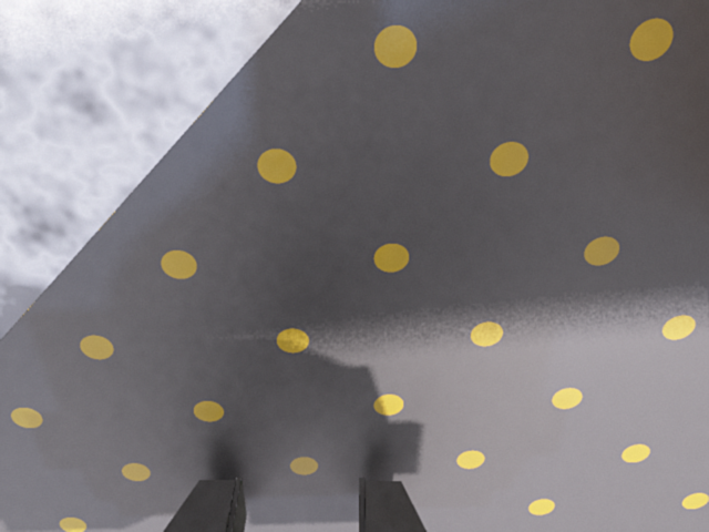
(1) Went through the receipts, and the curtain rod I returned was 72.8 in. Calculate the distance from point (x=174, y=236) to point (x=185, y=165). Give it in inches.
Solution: The direct distance between point (x=174, y=236) and point (x=185, y=165) works out to 0.5 in.
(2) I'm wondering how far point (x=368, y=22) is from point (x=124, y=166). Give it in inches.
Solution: Taking depth into account, point (x=124, y=166) and point (x=368, y=22) are 1.5 in apart.
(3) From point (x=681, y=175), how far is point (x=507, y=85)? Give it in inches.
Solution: As the crow flies, point (x=681, y=175) to point (x=507, y=85) is 1.2 in.
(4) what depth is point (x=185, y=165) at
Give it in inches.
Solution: The range from the camera to point (x=185, y=165) is 3.7 in.
